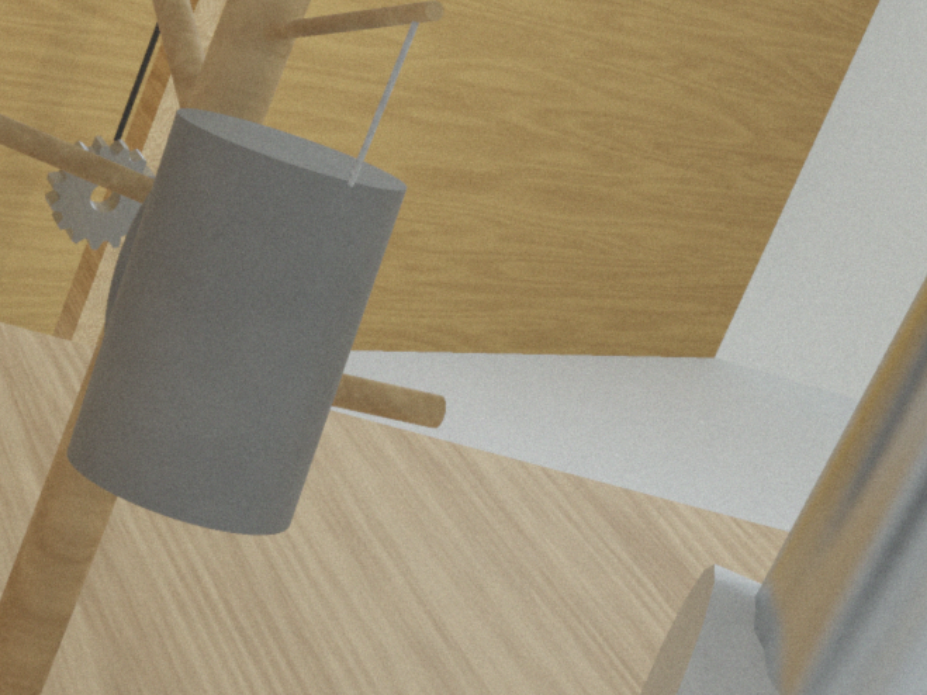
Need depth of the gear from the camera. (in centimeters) ~79 cm
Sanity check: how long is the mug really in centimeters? ~10.9 cm
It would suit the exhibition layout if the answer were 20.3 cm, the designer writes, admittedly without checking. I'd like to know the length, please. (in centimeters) ~10.9 cm
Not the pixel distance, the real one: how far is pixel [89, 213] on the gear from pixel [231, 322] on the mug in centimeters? ~18.6 cm
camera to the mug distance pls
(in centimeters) ~61.7 cm
